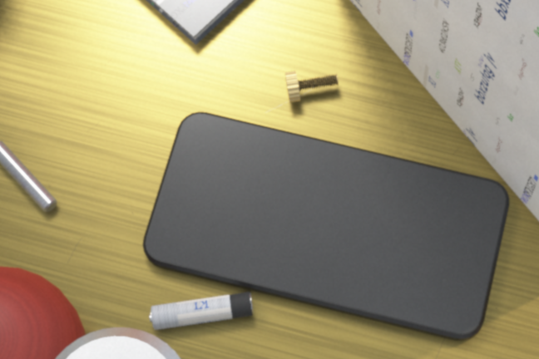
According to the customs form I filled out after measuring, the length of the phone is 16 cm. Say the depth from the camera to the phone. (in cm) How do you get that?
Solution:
True size ≈ 16.0 cm (your figure)
Opposite edges: (160, 183), (495, 265)
Size in pixels = √((495 − 160)² + (265 − 183)²) = 345 px
Focal length ≈ 1370 px
Depth = focal length × true size / size in pixels = 1370 × 16.0 / 345 = 63.5 cm
